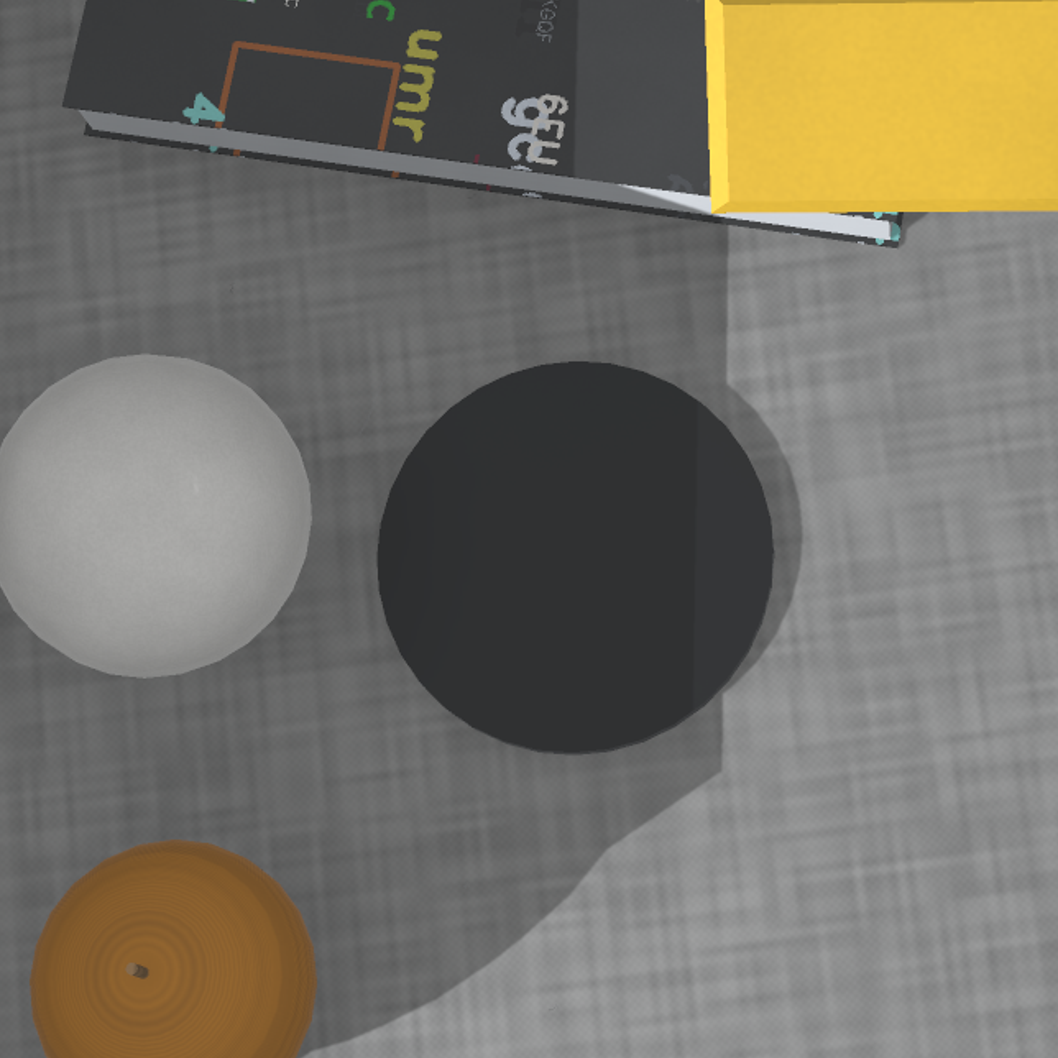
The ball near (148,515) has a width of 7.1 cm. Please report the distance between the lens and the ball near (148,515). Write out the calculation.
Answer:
Actual size ≈ 7.1 cm (your figure)
Endpoints: (14, 426), (281, 603)
Size in pixels = √((281 - 14)² + (603 - 426)²) = 320 px
Focal length ≈ 3320 px
Depth = focal length × actual size / size in pixels = 3320 × 7.1 / 320 = 73.7 cm
